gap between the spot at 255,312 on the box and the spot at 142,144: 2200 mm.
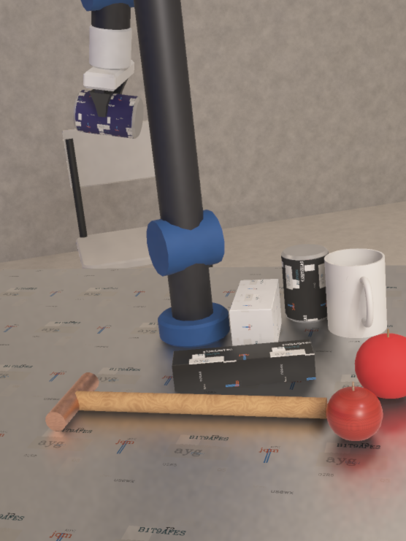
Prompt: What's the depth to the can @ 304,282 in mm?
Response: The range from the camera to the can @ 304,282 is 1447 mm.

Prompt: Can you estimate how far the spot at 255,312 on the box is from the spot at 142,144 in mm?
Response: Measured in 3D, the distance from the spot at 255,312 on the box to the spot at 142,144 is 2200 mm.

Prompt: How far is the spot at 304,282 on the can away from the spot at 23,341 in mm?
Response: Measured point to point, the spot at 304,282 on the can and the spot at 23,341 are 573 mm apart.

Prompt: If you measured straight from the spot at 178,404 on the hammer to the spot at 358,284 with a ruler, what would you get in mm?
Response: A straight line from the spot at 178,404 on the hammer to the spot at 358,284 would be 408 mm long.

